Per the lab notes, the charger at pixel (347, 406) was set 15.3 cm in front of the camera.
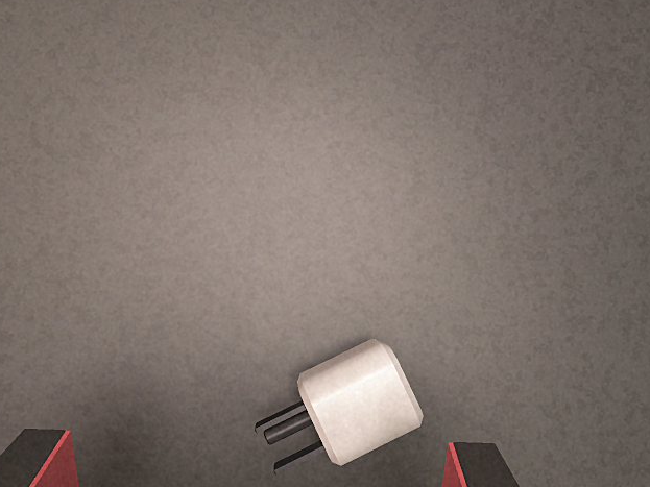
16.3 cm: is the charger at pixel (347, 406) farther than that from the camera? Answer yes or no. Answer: No.
